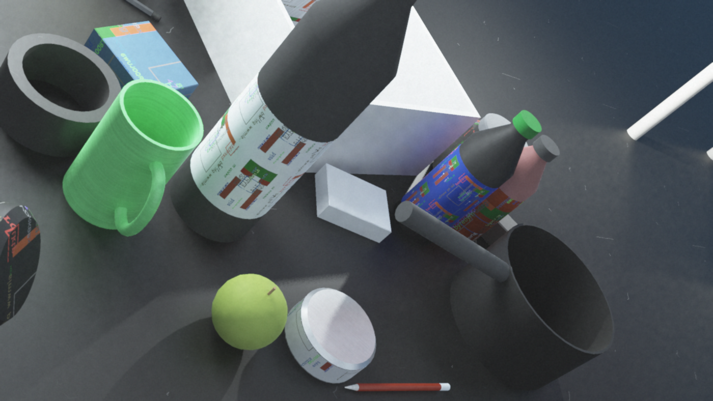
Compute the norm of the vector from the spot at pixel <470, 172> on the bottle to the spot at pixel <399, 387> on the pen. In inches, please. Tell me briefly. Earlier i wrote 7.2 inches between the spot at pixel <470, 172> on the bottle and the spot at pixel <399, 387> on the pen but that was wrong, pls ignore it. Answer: 9.8 inches
